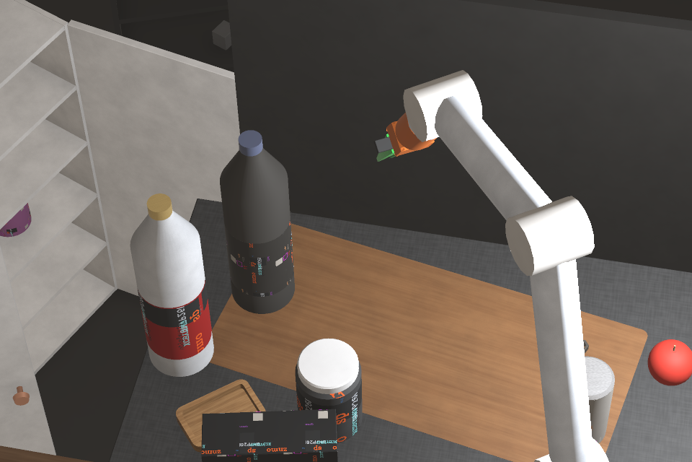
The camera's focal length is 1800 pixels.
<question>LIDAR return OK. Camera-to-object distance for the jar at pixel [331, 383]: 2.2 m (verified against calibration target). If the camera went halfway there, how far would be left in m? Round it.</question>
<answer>1.1 m</answer>
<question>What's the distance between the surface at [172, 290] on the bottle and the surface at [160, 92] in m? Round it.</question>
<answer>about 0.8 m</answer>
